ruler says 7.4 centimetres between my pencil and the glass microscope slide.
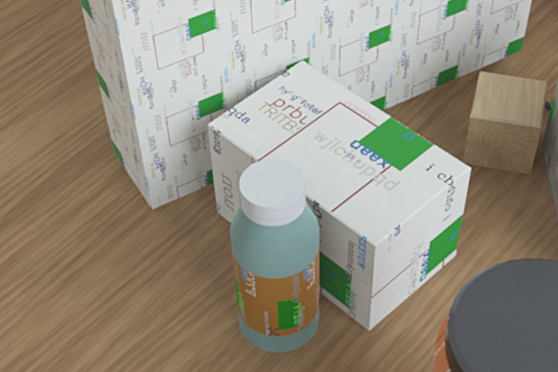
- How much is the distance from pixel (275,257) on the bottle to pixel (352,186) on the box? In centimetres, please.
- approximately 6.3 centimetres
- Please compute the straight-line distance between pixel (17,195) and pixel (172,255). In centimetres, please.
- approximately 10.8 centimetres
